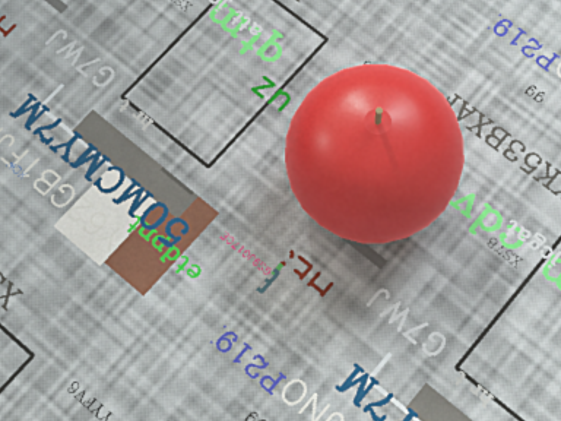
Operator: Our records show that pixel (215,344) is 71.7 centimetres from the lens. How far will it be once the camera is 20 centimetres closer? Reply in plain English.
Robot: That would be 51.7 centimetres.
